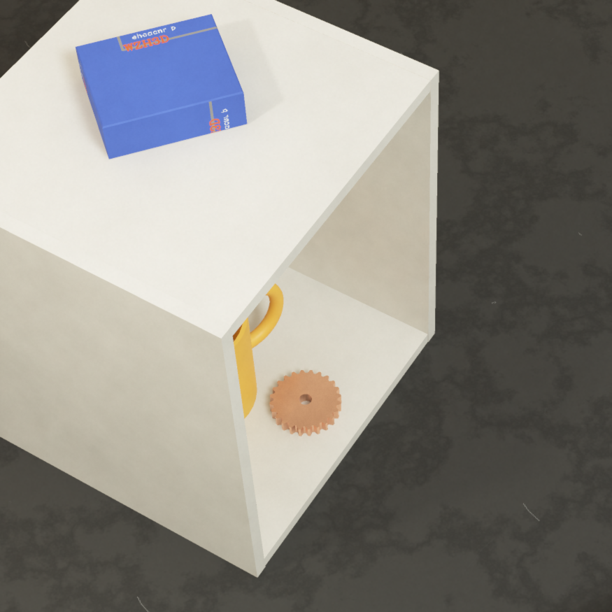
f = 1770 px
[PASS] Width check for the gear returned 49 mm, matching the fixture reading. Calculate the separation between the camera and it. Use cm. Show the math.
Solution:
Actual size ~ 4.9 cm, as given
Edges: (269, 403), (340, 403)
Apparent size = 340 - 269 = 71 px
Depth = focal length * actual size / apparent size = 1770 * 4.9 / 71 = 122.2 cm
